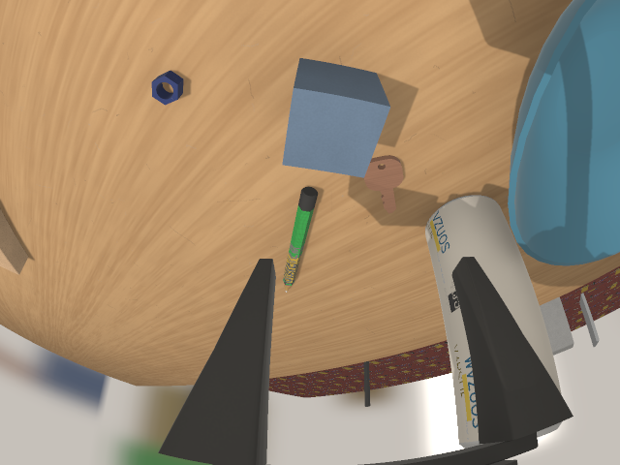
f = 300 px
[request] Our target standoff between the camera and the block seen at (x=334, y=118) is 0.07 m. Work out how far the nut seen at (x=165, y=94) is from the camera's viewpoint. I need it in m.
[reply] Approximately 0.12 m
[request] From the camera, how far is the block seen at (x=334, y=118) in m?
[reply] Approximately 0.1 m
